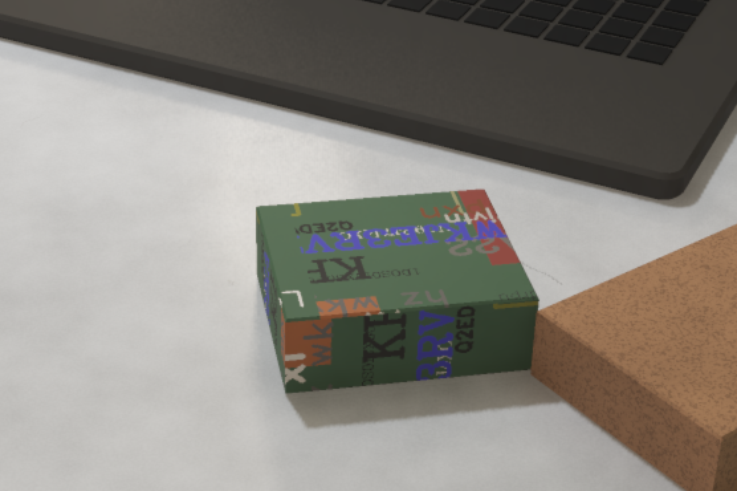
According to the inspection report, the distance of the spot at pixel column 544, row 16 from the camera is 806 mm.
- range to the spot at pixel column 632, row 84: 747 mm
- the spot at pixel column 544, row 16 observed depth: 806 mm
